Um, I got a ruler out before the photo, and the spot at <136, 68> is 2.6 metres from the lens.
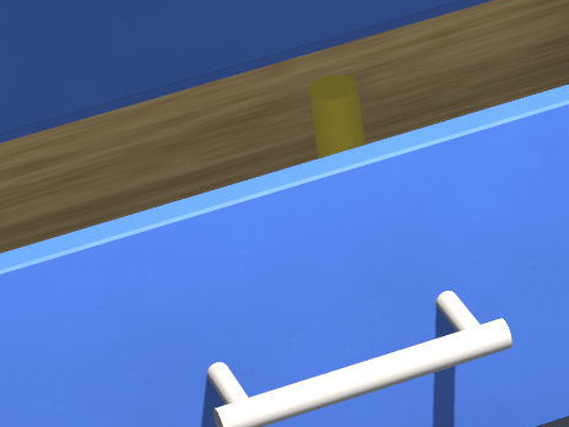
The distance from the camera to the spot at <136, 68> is 2.6 metres.
